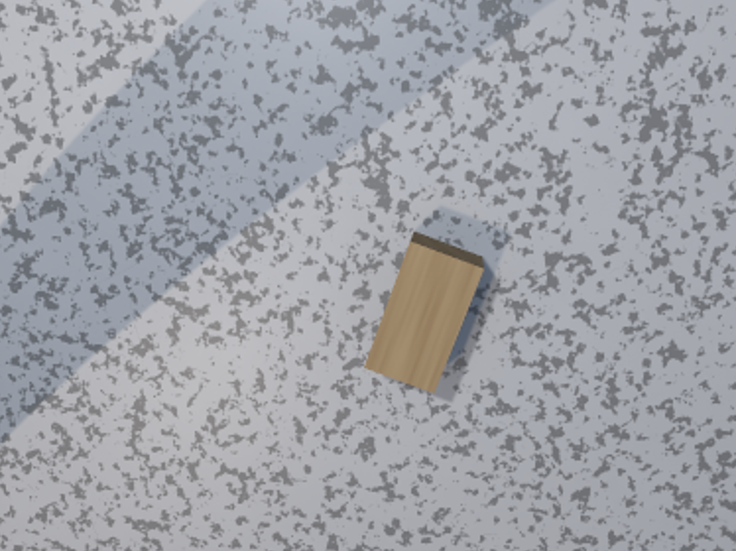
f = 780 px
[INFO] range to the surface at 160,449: 0.454 metres
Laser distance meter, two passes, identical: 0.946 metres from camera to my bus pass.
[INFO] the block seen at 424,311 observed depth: 0.385 metres
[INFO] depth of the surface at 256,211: 0.418 metres
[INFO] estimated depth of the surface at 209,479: 0.454 metres
